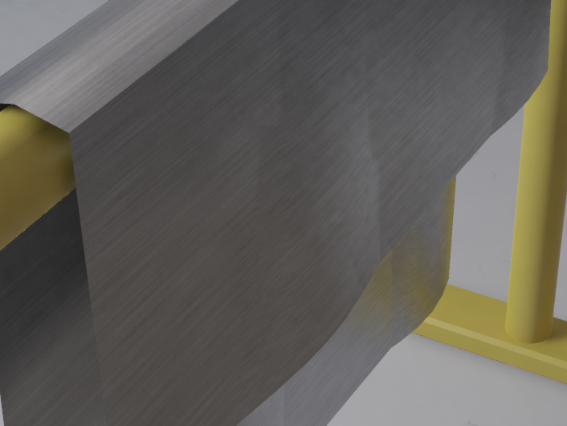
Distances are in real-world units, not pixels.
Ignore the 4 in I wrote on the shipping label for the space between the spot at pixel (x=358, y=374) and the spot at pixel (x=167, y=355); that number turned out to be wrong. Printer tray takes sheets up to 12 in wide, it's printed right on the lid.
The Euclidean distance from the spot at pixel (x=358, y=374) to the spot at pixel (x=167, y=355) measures 8 in.
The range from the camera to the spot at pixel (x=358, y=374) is 21 in.
